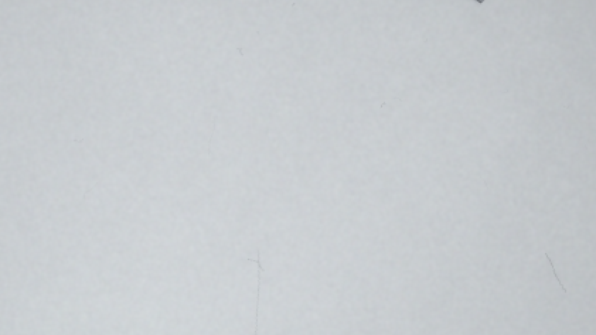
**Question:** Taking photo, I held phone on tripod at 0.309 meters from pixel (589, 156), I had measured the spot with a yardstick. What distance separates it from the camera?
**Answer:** 0.309 meters.

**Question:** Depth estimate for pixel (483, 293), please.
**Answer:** 0.254 meters.

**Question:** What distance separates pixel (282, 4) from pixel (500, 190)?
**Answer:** 0.122 meters.

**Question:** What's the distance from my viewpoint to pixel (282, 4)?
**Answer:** 0.288 meters.

